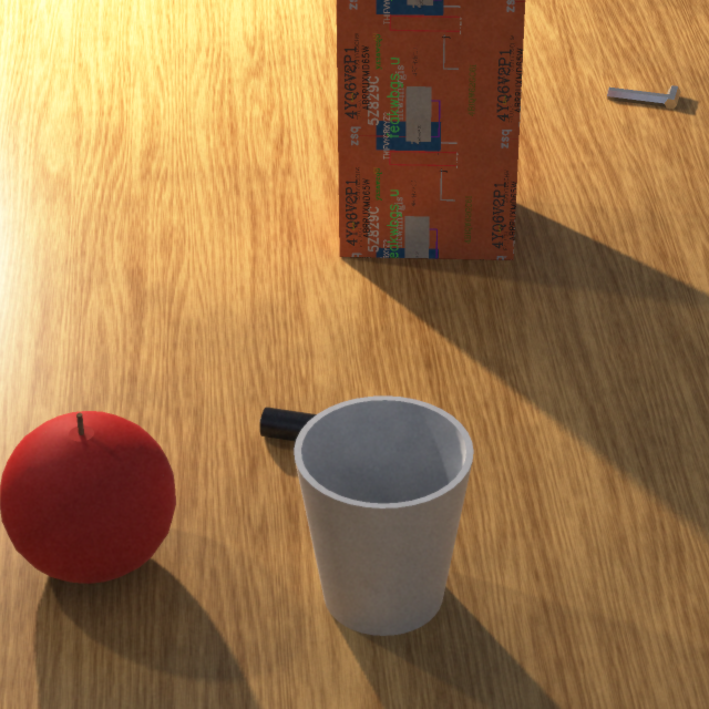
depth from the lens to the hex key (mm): 1258
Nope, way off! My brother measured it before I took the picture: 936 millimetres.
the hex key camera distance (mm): 936
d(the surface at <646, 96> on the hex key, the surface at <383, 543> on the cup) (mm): 371
